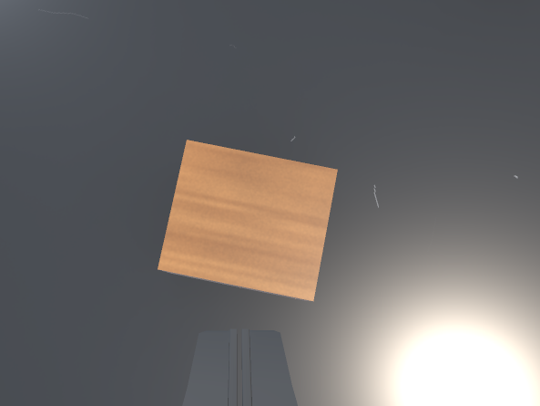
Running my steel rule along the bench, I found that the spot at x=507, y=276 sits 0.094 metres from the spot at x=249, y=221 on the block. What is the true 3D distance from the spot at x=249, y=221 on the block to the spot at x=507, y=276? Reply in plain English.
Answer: In the real scene, the spot at x=249, y=221 on the block and the spot at x=507, y=276 are separated by 0.094 metres, point to point.
